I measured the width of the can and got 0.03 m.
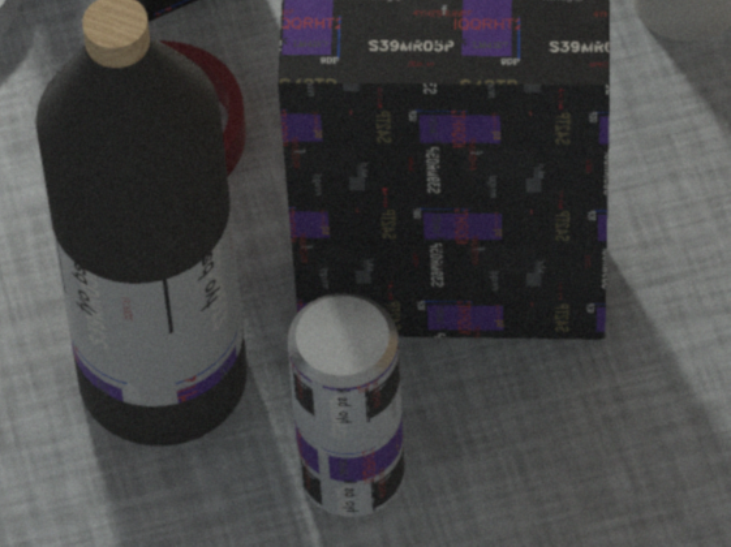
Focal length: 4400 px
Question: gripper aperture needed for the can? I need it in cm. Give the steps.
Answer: True size = 3.0 cm (your figure)
There's nothing to calculate: the width is 3.0 cm.
